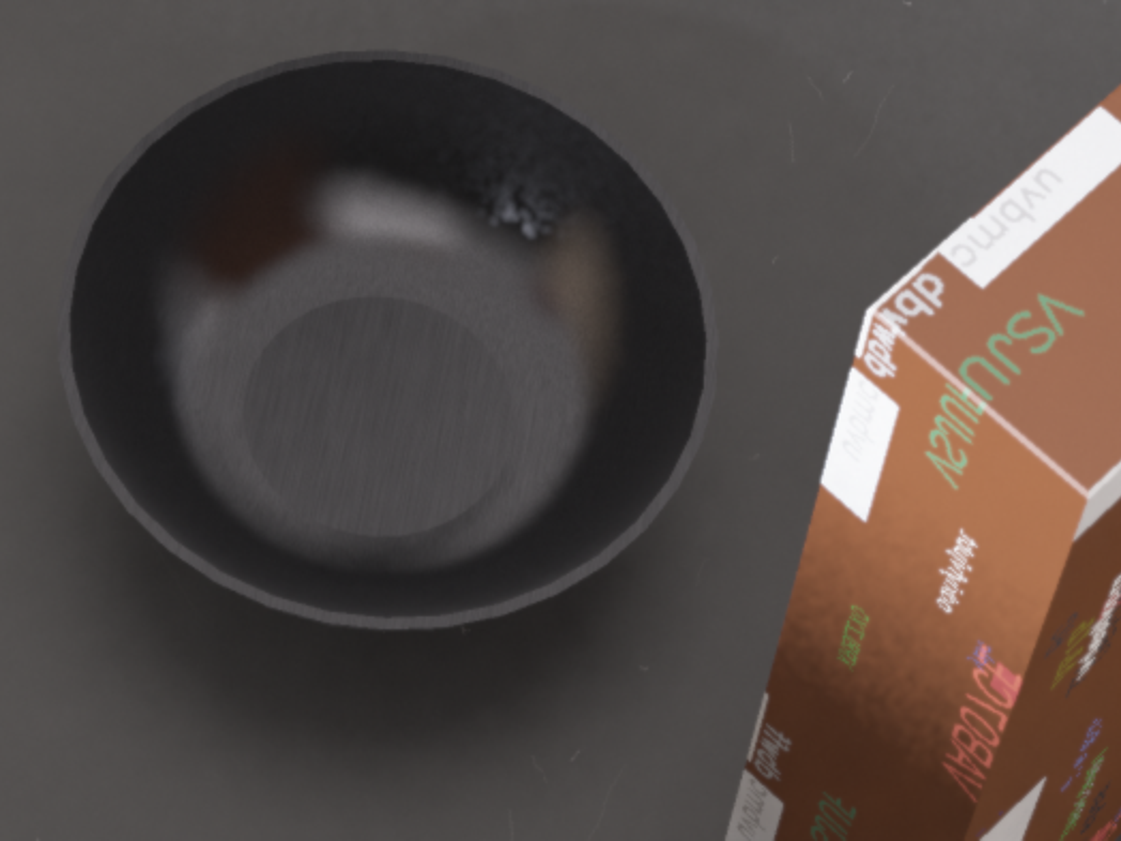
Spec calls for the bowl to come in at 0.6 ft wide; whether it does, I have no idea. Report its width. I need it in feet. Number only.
0.5
